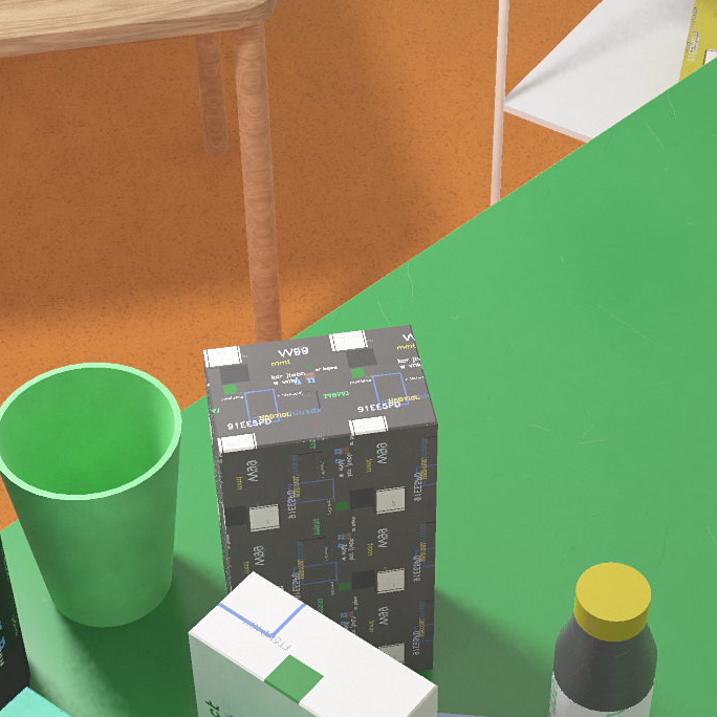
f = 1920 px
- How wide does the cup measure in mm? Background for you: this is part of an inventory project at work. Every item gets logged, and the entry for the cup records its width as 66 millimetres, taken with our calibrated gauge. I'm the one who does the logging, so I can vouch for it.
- 66 millimetres
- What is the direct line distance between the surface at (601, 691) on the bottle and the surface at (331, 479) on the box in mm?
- 121 millimetres
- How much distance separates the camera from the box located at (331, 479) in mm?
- 688 millimetres
